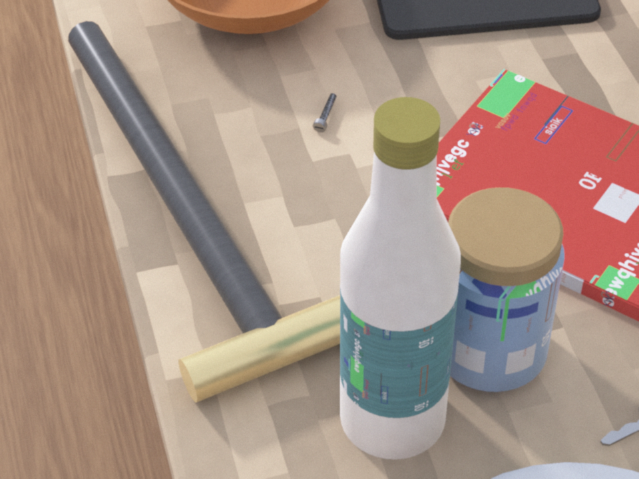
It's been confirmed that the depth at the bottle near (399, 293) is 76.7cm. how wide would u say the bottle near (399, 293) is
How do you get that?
Distance from the camera = 76.7 cm, as given
Edges: (340, 278), (458, 278)
Size in the image = 458 - 340 = 118 px
Focal length ≈ 1450 px
Actual size = distance from the camera × size in the image / focal length = 76.7 × 118 / 1450 = 6.2 cm
